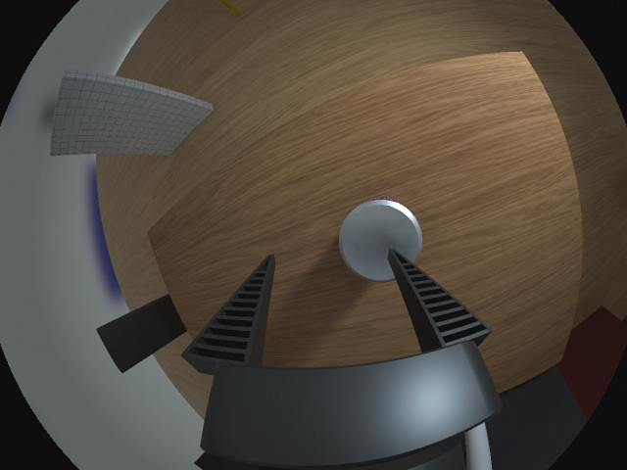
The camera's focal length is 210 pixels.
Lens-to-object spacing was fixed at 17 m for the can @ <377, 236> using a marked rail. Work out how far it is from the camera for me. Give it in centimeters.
I think there's been a mix-up: it looks like 16.6 cm, not 17 m.

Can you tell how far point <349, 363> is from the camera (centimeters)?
Somewhere near 33.1 cm.

